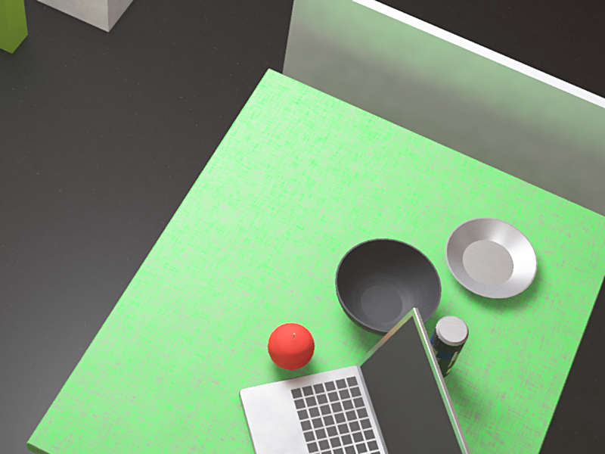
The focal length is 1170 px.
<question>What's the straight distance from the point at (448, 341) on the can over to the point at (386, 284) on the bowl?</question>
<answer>About 0.22 m, straight-line.</answer>
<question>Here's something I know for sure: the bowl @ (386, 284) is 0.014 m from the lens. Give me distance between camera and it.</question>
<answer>It looks closer to 2.04 m, so I'd double-check that 0.014 m.</answer>
